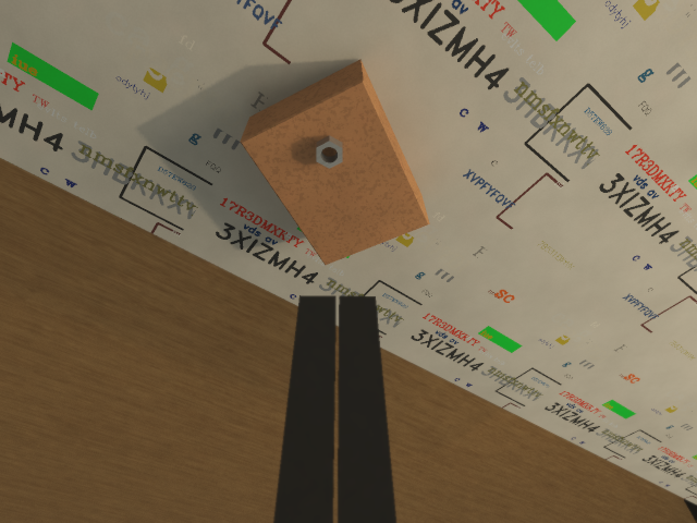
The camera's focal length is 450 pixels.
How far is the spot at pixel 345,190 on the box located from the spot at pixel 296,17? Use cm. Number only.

8.7

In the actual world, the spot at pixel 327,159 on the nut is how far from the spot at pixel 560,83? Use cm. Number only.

13.2

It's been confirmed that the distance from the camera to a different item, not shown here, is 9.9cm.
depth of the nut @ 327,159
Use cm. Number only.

22.7

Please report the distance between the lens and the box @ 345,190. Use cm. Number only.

24.2

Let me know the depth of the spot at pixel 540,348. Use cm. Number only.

38.1

